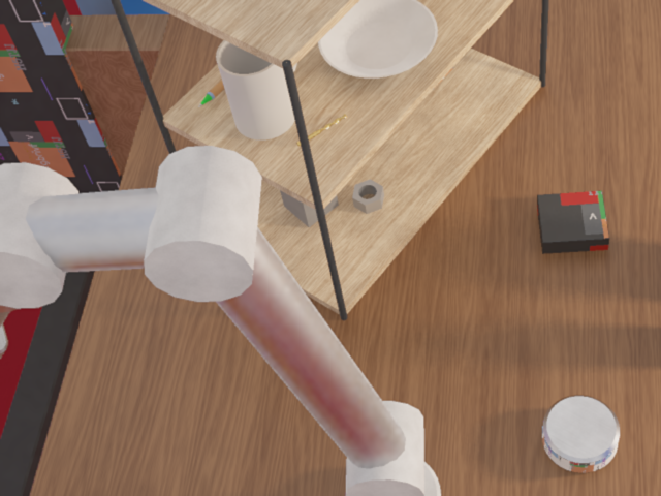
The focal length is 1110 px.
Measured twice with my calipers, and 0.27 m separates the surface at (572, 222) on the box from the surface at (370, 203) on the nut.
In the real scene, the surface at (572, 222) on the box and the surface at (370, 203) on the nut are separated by 0.27 m, point to point.
